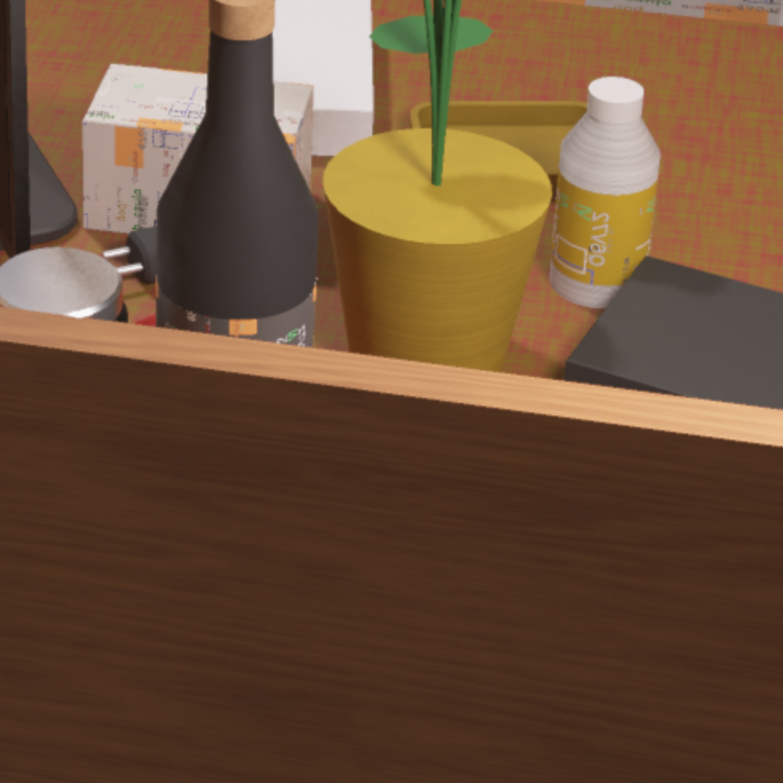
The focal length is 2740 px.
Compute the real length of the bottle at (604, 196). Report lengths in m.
0.13 meters.

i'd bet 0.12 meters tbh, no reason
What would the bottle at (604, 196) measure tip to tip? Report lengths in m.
0.13 meters.

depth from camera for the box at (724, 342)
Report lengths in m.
1.46 meters.

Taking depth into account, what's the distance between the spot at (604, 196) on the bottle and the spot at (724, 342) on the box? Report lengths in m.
0.11 meters.

